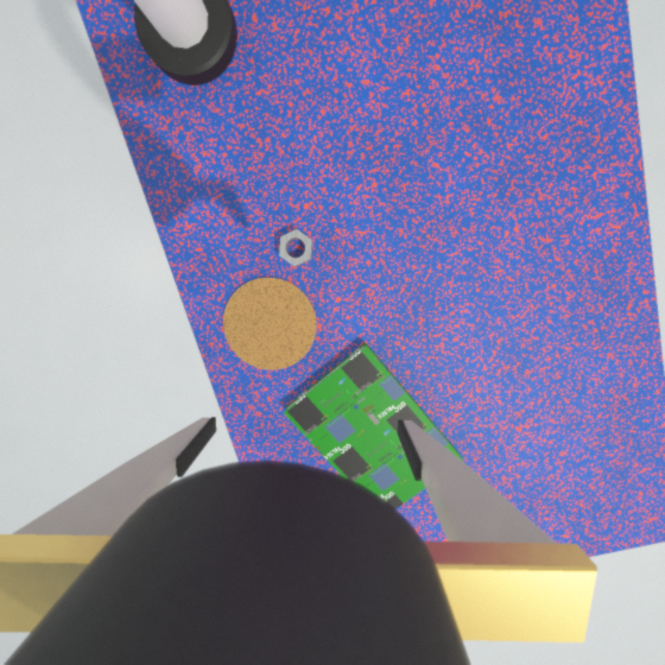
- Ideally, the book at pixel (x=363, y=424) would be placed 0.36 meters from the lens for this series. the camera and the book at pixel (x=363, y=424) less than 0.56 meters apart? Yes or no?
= Yes.
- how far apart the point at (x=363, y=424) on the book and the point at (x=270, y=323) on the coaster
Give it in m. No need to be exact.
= 0.15
